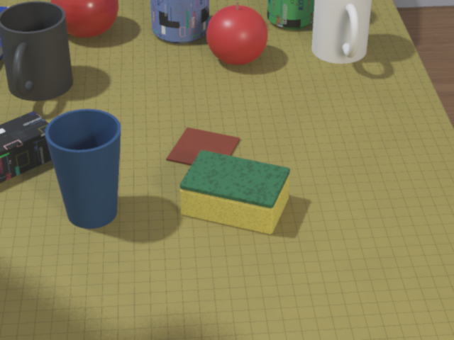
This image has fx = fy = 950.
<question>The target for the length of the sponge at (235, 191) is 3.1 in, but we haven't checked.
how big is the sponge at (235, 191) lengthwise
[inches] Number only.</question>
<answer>4</answer>
